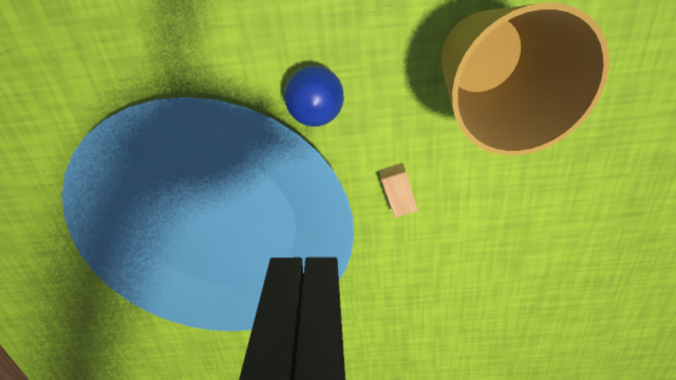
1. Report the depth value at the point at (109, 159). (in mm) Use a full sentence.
The distance from the camera to the point at (109, 159) is 316mm.
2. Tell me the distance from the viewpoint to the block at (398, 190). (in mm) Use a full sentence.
Measured from the camera, the block at (398, 190) is 328mm away.
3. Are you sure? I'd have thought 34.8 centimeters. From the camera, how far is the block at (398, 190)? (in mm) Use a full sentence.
The distance between the lens and the block at (398, 190) is 328mm.
